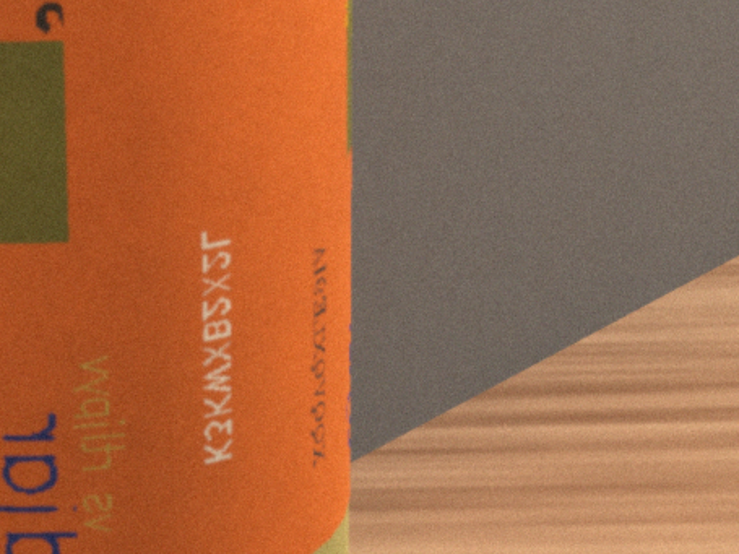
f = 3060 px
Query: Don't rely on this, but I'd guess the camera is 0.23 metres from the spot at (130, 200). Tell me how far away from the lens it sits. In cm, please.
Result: around 31.5 centimetres
